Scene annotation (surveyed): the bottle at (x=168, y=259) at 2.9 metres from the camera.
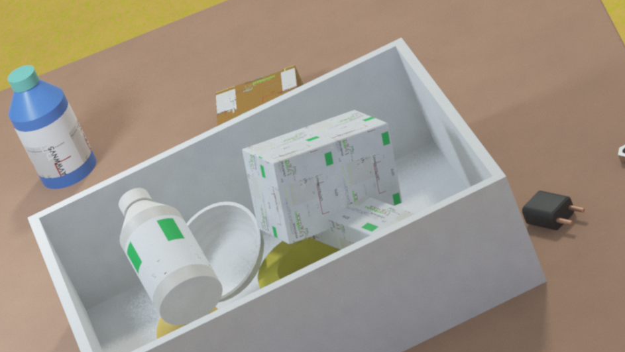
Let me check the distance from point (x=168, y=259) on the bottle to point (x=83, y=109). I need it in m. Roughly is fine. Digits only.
0.7
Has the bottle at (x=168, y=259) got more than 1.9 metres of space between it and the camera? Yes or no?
Yes.
